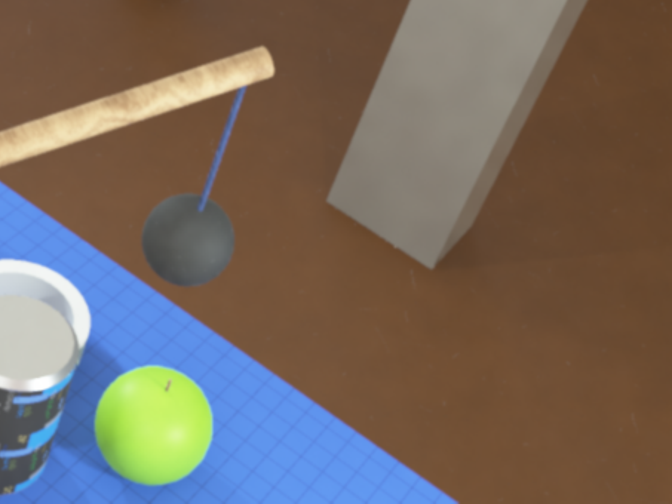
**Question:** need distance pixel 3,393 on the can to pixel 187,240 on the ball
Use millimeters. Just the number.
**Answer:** 216

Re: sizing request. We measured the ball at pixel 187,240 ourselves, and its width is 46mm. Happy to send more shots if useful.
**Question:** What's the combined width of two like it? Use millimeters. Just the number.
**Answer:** 92

